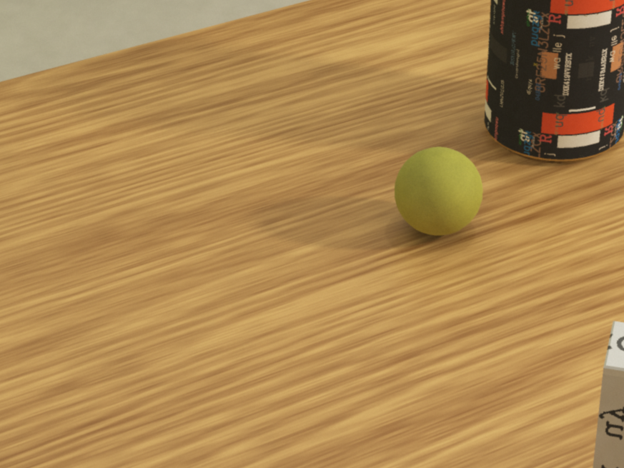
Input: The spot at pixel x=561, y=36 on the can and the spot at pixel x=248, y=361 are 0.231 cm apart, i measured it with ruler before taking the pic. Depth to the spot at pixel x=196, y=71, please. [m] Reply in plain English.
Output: Close to 1.036 m.
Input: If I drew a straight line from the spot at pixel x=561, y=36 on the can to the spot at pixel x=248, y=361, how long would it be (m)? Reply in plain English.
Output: I think there's been a mix-up: it looks like 0.231 m, not 0.231 cm.
